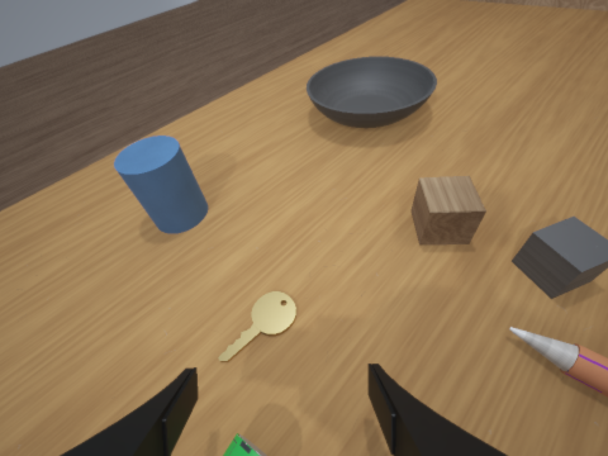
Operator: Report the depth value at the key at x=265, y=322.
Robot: 6.8 in
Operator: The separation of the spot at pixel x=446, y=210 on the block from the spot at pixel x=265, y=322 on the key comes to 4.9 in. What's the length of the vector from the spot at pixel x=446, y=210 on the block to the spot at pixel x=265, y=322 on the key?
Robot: 4.9 in
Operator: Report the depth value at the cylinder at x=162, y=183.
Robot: 7.7 in
